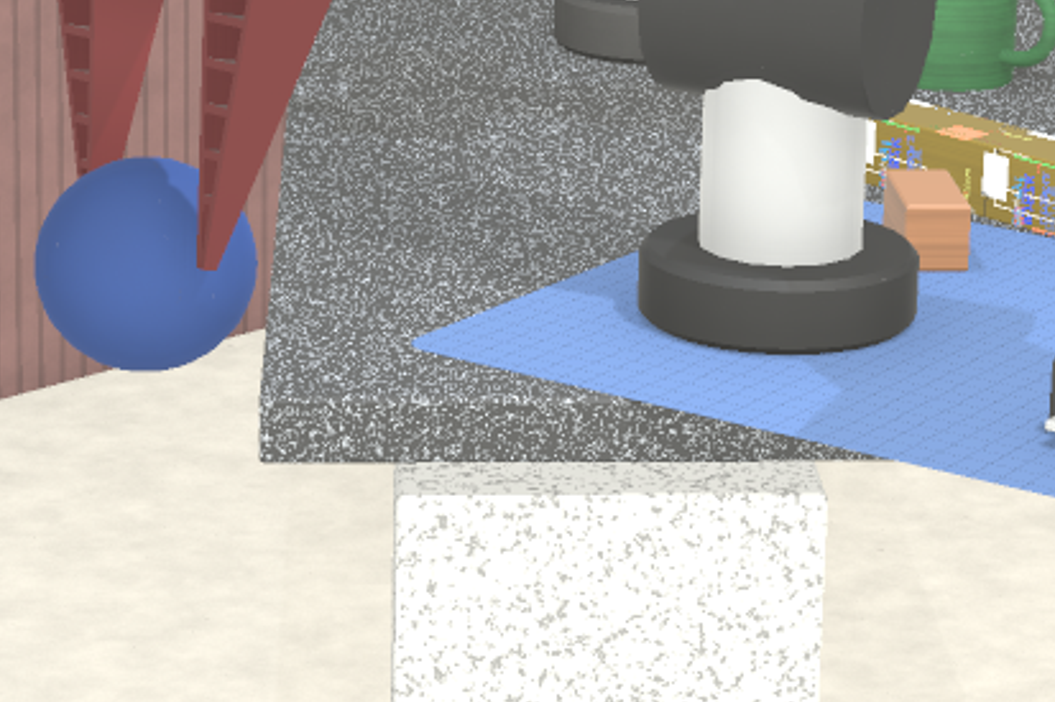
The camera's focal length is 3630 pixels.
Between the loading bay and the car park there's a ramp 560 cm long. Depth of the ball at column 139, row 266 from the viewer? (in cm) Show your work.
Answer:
Physical size ≈ 6.7 cm
Opposite edges: (68, 189), (220, 341)
Size in the image = √((220 − 68)² + (341 − 189)²) = 215 px
Depth = focal length × physical size / size in the image = 3630 × 6.7 / 215 = 113.1 cm
